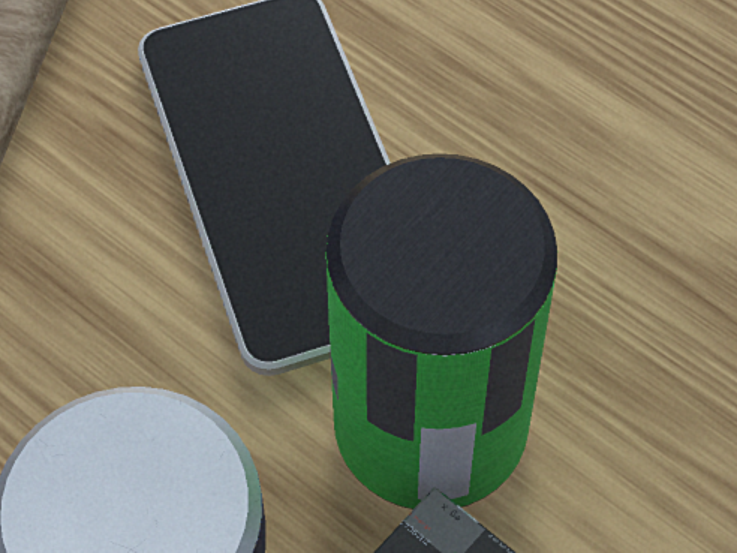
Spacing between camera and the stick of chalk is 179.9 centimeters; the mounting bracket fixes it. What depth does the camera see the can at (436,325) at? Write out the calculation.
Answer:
Physical span ≈ 6.3 cm
Endpoints: (330, 331), (546, 331)
Span in pixels = 546 - 330 = 216 px
Focal length ≈ 1800 px
Distance = focal length × physical span / span in pixels = 1800 × 6.3 / 216 = 52.5 cm
